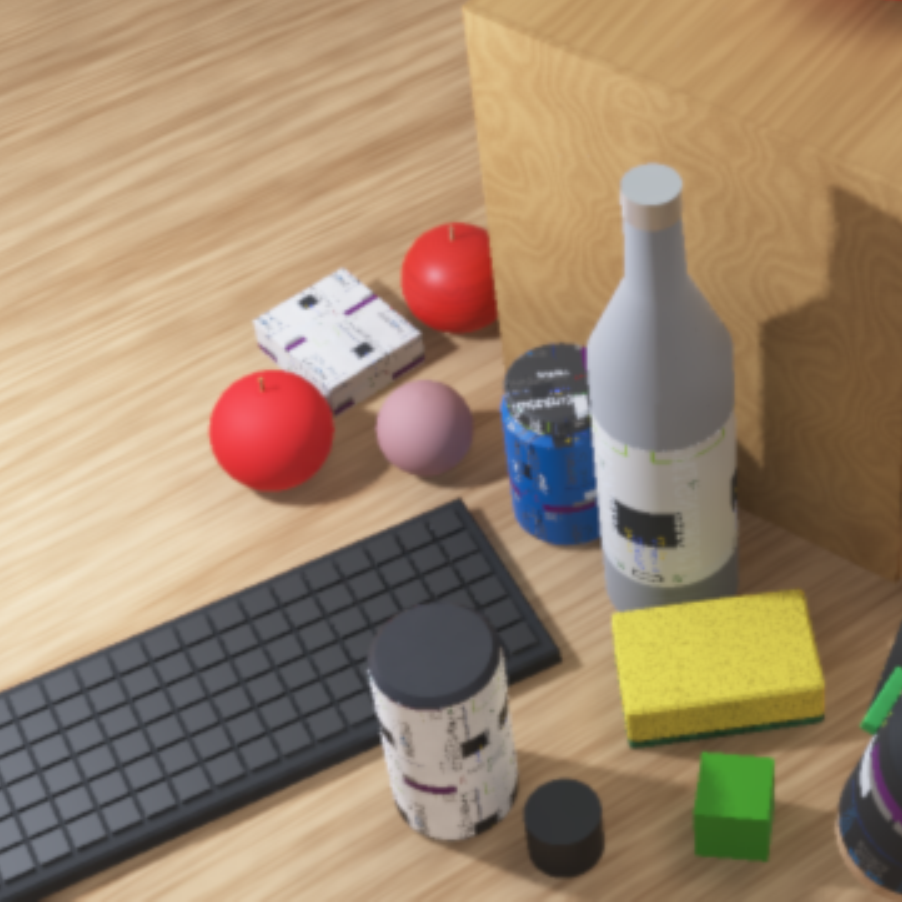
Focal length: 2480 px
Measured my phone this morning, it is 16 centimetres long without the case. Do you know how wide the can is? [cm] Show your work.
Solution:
Depth ≈ 123.6 cm
Edges: (379, 730), (508, 711)
Size in pixels = √((508 - 379)² + (730 - 711)²) = 130 px
Actual size = depth · size in pixels / focal length = 123.6 · 130 / 2480 = 6.5 cm
